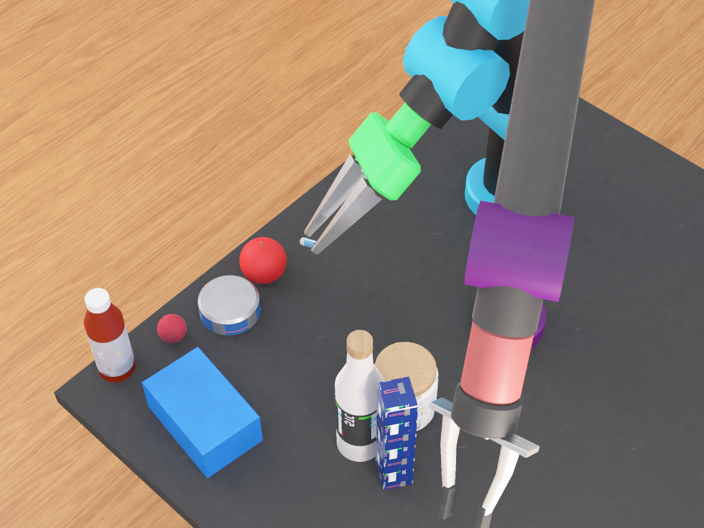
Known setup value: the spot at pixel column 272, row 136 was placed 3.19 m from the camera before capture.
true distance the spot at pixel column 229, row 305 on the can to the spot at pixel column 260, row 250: 0.1 m
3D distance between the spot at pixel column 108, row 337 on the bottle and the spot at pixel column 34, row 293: 1.2 m
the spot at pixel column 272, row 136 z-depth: 3.19 m
